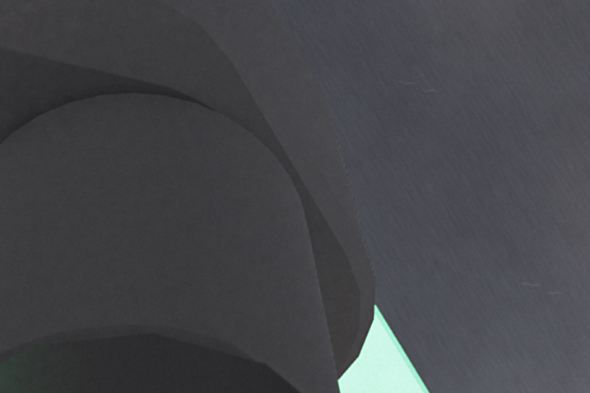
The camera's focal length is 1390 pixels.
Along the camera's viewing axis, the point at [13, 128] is 175 mm out.
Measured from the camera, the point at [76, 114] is 168 mm away.
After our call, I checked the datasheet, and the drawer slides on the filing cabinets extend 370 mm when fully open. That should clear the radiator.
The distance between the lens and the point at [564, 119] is 1412 mm.
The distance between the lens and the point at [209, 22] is 172 mm.
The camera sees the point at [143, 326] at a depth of 127 mm.
